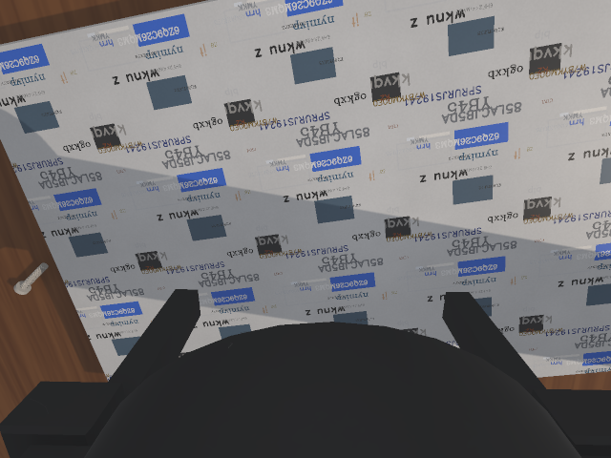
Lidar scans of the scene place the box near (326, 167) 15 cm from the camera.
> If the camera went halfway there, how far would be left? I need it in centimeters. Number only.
7.5
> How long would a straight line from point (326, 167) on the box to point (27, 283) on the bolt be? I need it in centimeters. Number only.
18.3
